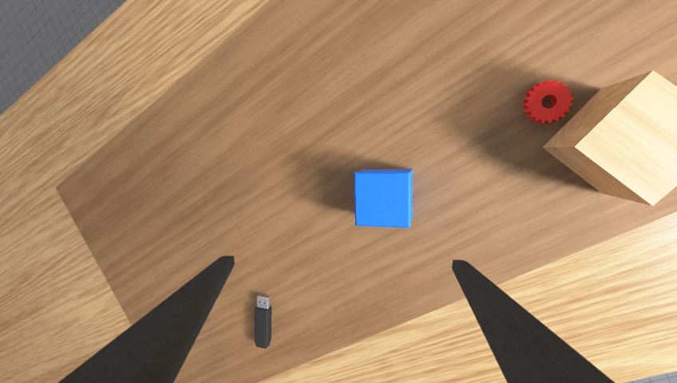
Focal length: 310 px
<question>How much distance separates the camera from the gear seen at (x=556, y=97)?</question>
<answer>Depth: 22.2 centimeters.</answer>
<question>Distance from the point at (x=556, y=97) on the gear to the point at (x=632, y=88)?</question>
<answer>My estimate is 4.9 centimeters.</answer>
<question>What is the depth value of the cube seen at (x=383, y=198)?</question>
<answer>Maybe 23.1 centimeters.</answer>
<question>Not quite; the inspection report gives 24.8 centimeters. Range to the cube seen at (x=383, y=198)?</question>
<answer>24.8 centimeters, going by the figure you gave.</answer>
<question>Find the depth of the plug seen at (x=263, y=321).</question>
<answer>The depth is 33.2 centimeters.</answer>
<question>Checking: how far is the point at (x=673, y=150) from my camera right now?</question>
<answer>That's 18.6 centimeters.</answer>
